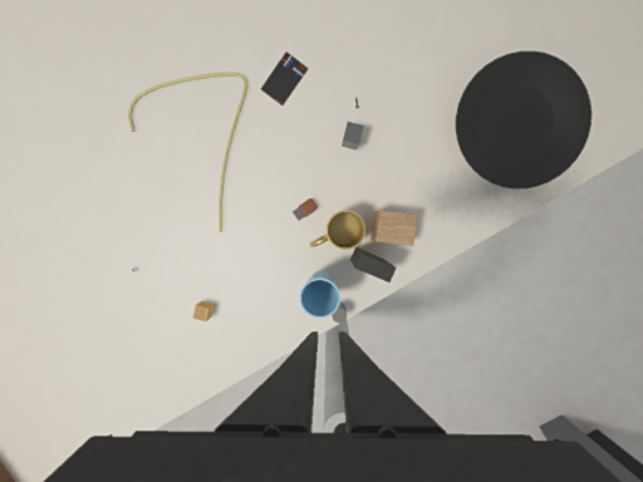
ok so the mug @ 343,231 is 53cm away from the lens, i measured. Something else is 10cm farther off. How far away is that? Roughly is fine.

63cm

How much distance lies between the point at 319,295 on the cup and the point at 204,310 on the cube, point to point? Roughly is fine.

About 23cm

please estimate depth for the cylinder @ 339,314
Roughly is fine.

About 51cm

